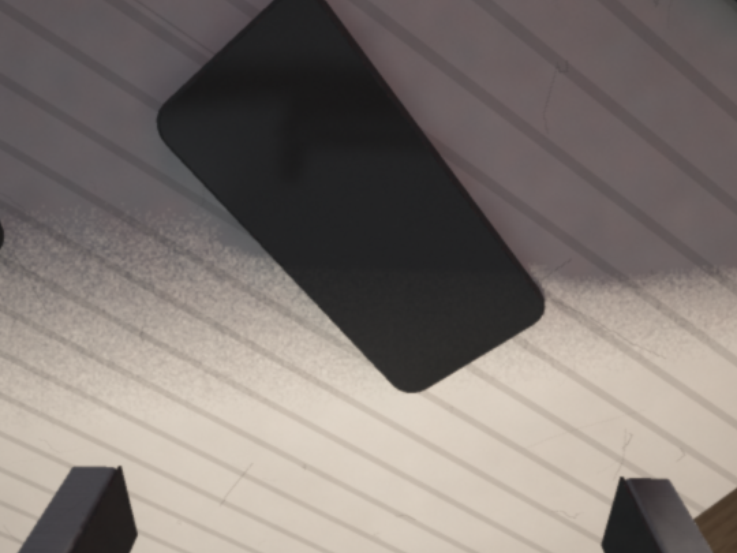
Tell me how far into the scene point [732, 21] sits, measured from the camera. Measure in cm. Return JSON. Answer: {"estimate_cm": 19.9}
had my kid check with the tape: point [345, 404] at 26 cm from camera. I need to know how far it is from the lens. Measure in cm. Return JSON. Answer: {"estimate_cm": 26}
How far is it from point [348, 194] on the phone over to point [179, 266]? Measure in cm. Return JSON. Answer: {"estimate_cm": 7.6}
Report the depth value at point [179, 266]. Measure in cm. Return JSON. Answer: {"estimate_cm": 23.1}
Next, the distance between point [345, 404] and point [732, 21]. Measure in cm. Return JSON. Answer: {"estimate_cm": 20.2}
